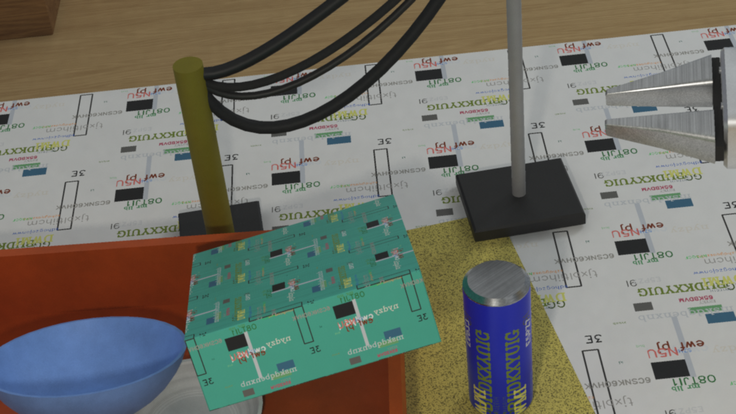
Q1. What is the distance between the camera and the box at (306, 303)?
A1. 104.2 cm

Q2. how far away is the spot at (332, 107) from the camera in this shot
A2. 129.7 cm

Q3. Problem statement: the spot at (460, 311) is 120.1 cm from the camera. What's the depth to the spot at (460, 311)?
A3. 120.1 cm

